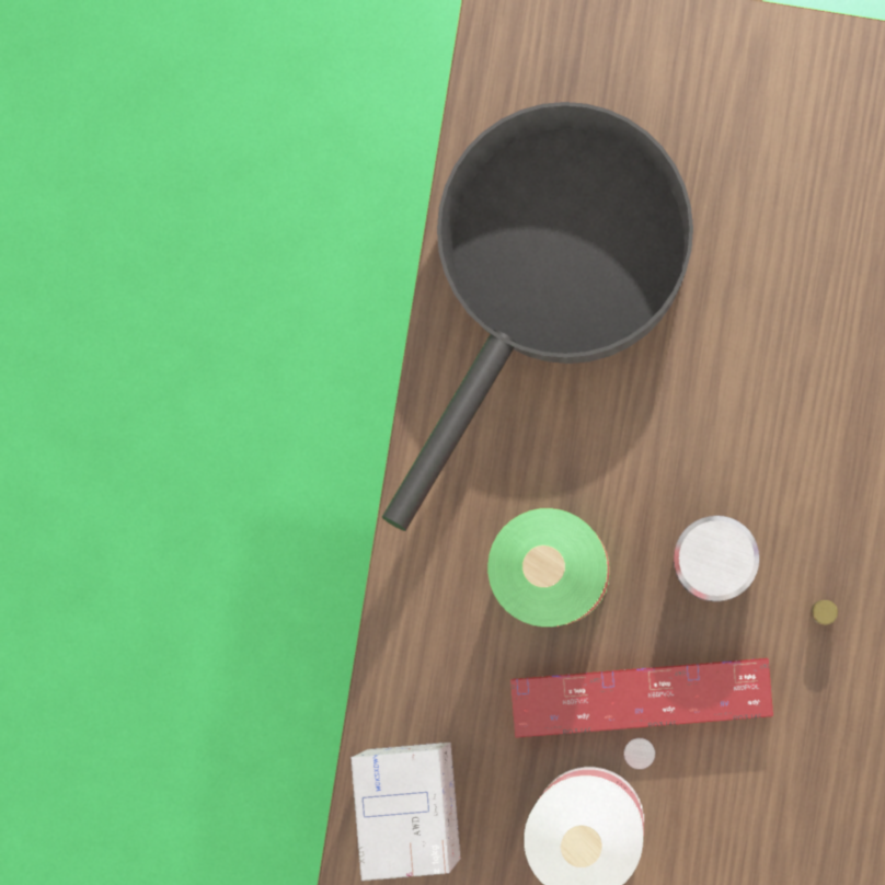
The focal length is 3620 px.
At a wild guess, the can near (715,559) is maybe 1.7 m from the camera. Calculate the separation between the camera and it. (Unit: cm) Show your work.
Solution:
Real size ≈ 6.5 cm
Opposite edges: (674, 558), (758, 558)
Apparent size = 758 − 674 = 84 px
Depth = focal length × real size ÷ apparent size = 3620 × 6.5 ÷ 84 = 280.1 cm
